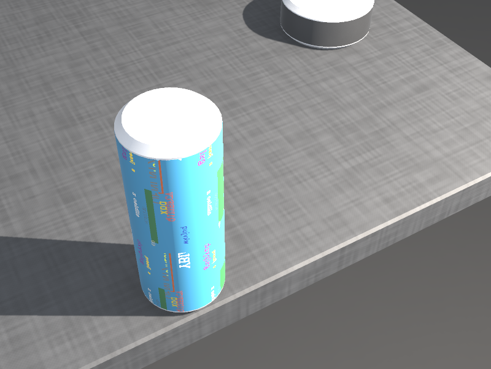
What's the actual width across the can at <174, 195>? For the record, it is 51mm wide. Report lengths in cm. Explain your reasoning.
True size ≈ 5.1 cm (your figure)
Answer: 5.1 cm
